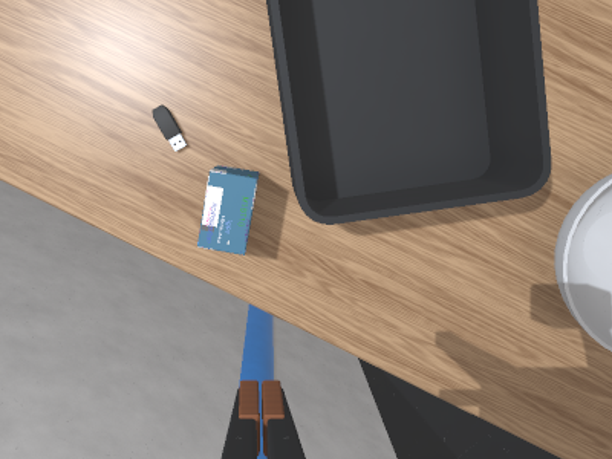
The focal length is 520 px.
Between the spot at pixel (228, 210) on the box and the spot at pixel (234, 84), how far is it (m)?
0.121
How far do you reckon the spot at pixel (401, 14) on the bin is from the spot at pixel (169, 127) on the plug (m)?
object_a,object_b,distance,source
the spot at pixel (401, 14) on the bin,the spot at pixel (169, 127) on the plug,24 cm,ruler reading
0.24
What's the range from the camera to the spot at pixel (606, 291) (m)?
0.533
